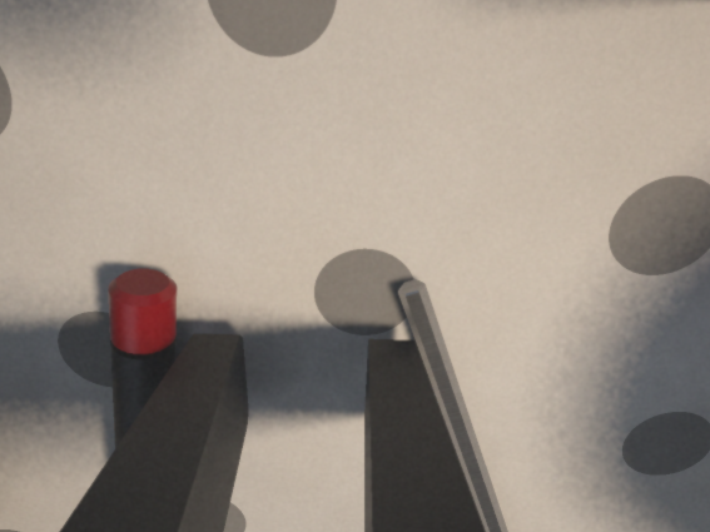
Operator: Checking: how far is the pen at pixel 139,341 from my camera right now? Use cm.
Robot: The distance from the camera to the pen at pixel 139,341 is 7.7 centimeters.
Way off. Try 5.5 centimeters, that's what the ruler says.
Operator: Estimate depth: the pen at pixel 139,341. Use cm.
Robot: The scene depth at the pen at pixel 139,341 is 5.5 centimeters.
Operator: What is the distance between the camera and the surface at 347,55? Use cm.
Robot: The scene depth at the surface at 347,55 is 4.8 centimeters.
